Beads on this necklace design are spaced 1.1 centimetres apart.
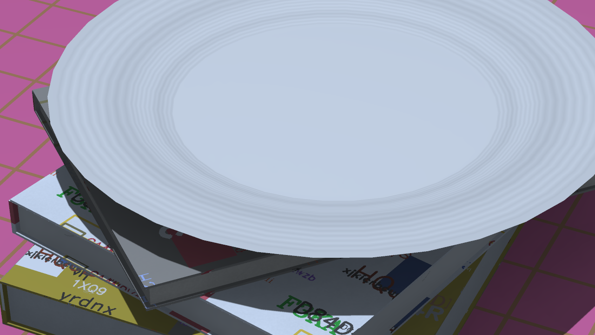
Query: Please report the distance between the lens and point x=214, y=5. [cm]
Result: roughly 69.9 centimetres
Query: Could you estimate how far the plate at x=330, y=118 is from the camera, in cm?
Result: roughly 64.1 centimetres
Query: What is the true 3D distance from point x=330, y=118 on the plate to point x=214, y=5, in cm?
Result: roughly 8.9 centimetres
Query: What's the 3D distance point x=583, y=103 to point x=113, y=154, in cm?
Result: roughly 17.7 centimetres
